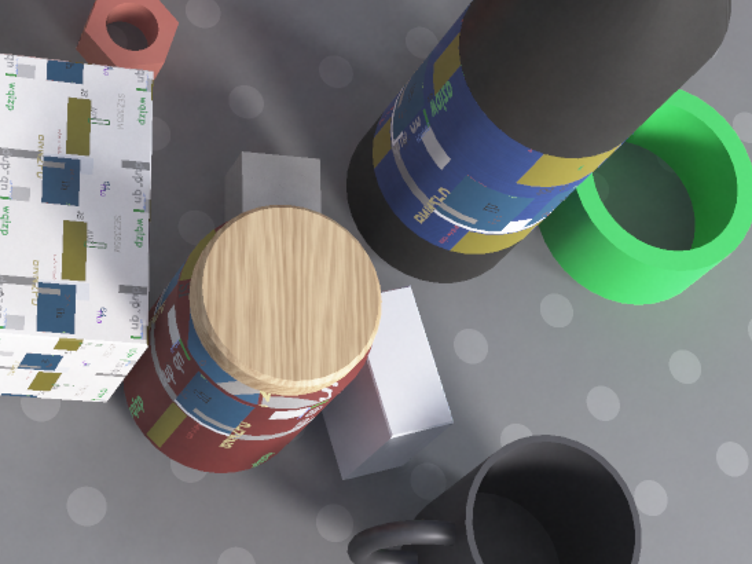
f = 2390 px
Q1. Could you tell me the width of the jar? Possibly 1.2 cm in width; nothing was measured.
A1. 8 cm

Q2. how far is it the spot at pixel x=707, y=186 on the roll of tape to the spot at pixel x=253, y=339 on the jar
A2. 30.8 cm

